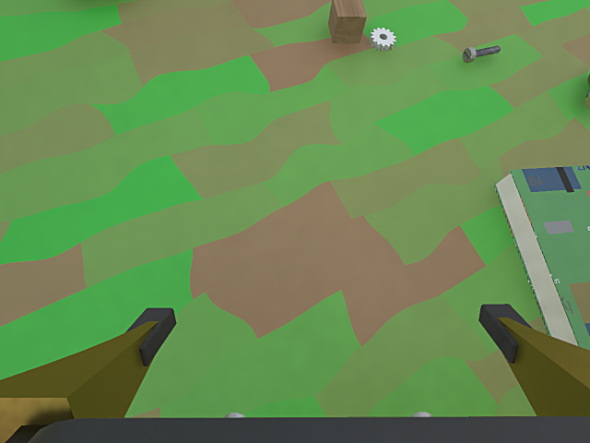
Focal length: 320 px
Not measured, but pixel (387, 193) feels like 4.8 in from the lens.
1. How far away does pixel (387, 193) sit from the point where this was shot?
About 11.1 in.
